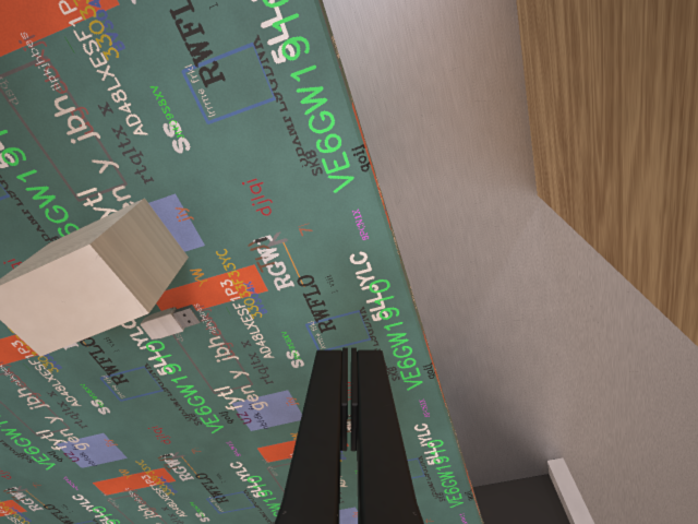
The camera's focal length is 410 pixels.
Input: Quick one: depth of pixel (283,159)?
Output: roughly 20.7 centimetres
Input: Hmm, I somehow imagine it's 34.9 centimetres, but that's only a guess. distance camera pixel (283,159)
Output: roughly 20.7 centimetres
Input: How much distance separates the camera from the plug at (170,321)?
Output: roughly 24.9 centimetres
